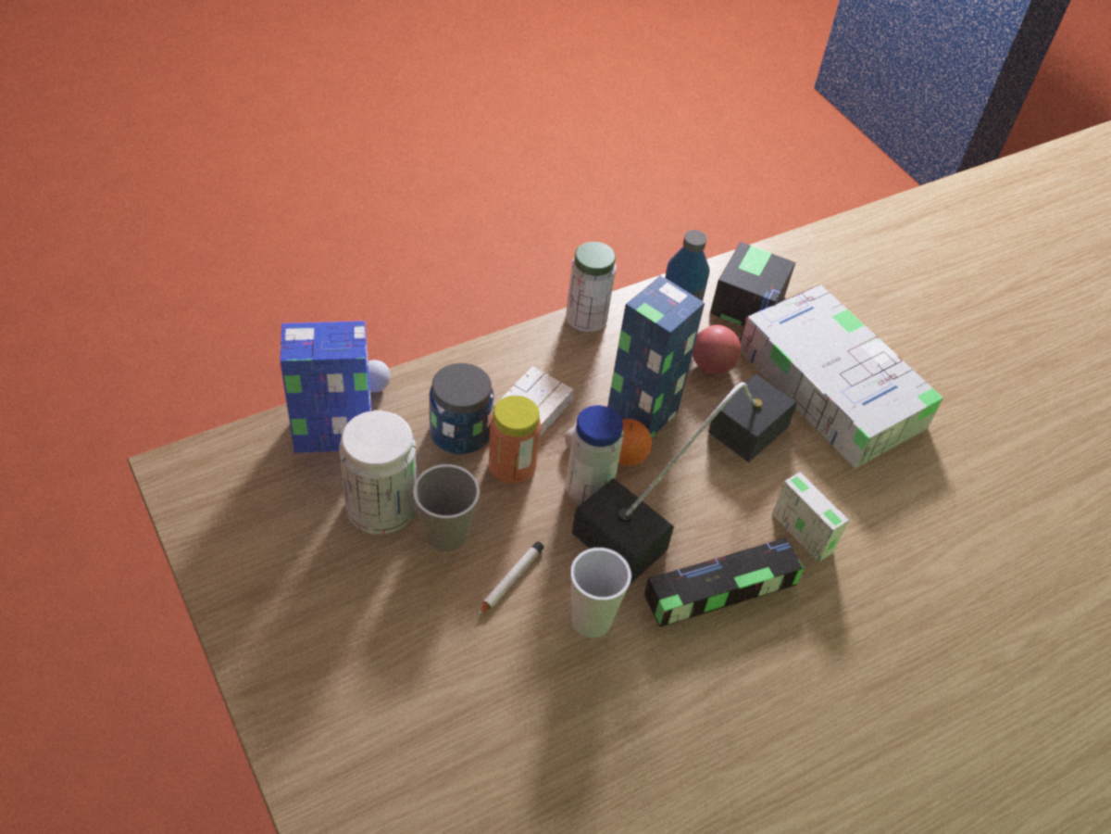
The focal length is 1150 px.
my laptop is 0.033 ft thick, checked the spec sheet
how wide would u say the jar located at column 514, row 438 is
Around 0.2 ft across.
